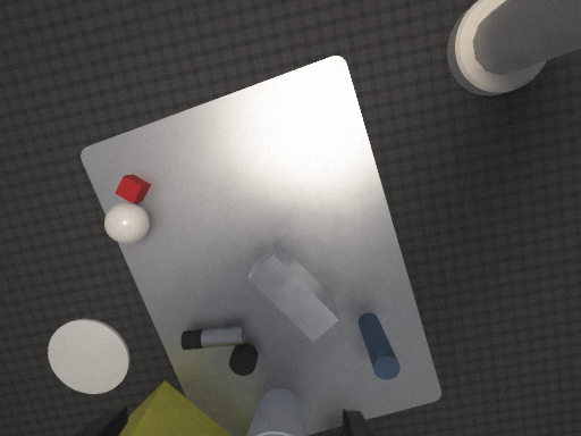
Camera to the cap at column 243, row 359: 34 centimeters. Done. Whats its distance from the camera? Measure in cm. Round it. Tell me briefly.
You said it's 34 centimeters.

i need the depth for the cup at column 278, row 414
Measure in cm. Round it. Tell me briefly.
The depth is 32 centimeters.

